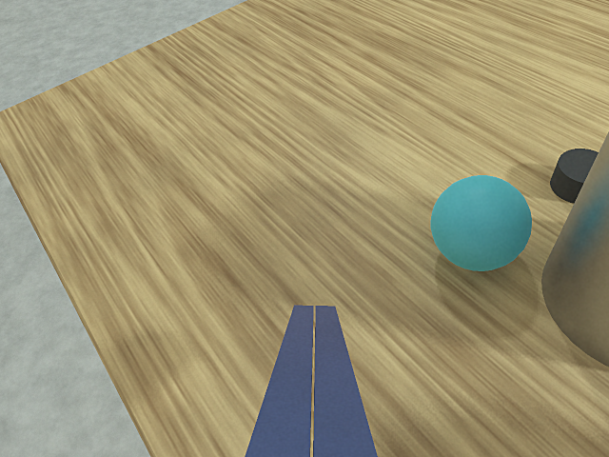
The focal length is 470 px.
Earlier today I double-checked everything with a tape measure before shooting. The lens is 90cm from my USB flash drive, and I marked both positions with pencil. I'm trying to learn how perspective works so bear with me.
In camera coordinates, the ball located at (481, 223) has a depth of 18.7cm.
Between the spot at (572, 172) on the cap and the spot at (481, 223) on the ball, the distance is 7.7cm.
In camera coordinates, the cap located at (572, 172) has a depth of 22.7cm.
